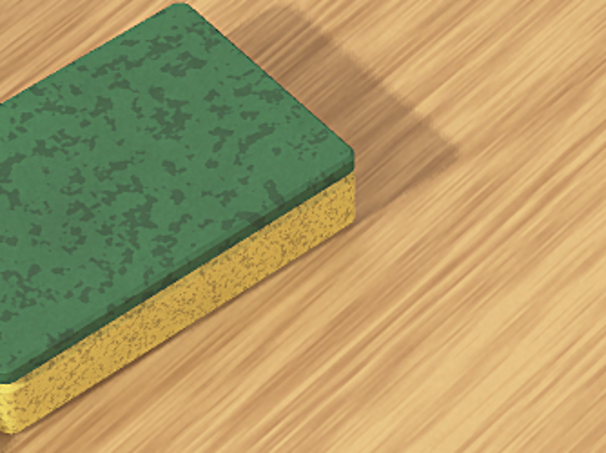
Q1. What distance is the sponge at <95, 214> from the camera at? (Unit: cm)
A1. Around 82.5 cm.

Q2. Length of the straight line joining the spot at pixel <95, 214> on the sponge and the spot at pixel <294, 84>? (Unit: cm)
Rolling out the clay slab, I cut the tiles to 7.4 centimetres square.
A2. Around 8.2 cm.

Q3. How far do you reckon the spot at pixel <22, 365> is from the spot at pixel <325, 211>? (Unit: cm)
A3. Around 8.7 cm.

